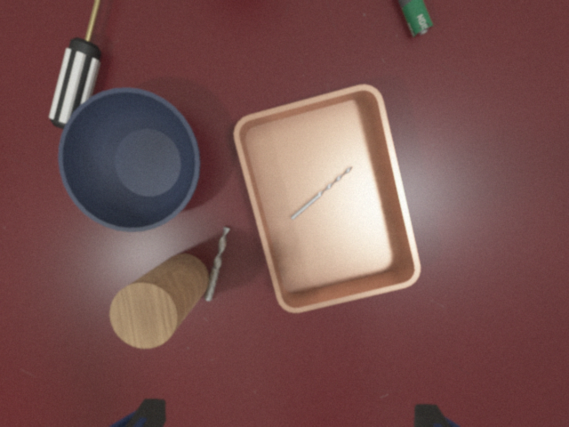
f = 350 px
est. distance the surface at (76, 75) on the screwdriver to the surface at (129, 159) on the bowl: 6.7 cm
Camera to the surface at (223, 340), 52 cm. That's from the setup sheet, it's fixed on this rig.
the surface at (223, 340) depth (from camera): 52 cm
